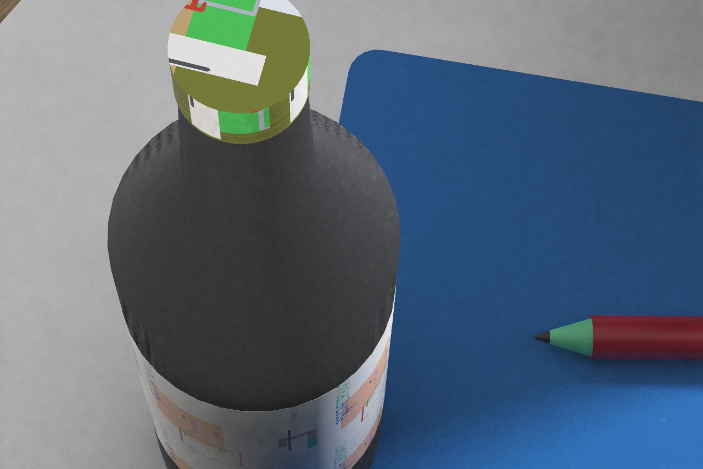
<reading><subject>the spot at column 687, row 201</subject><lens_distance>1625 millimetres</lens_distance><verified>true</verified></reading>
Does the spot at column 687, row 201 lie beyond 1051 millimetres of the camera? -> yes
